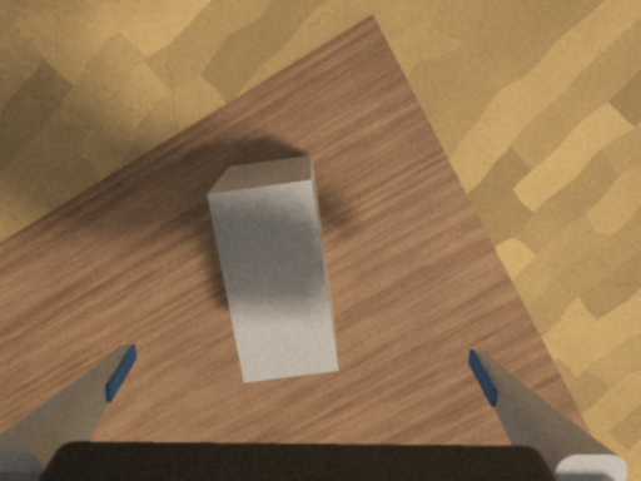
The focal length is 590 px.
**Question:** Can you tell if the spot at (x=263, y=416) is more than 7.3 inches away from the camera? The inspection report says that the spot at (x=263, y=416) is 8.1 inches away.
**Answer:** Yes.

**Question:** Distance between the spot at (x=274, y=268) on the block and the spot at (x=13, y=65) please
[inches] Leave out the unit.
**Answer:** 3.9

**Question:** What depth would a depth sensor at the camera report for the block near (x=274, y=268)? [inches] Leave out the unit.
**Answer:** 5.8

